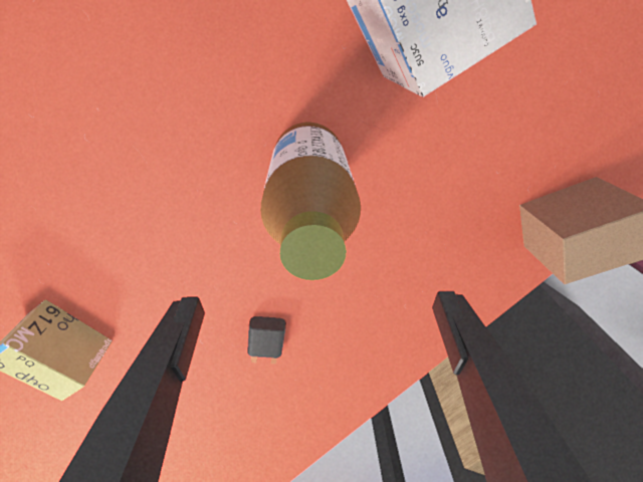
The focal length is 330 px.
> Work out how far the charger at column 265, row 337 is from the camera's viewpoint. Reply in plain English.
Close to 34.1 cm.
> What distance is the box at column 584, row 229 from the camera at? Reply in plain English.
Maybe 24.5 cm.
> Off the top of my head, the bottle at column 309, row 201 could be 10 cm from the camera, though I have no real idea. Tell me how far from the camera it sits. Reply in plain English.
About 15.7 cm.
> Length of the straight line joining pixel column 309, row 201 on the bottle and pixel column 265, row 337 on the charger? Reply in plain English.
I'd say 22.5 cm.
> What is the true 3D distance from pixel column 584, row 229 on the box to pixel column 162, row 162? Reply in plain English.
32.4 cm or so.
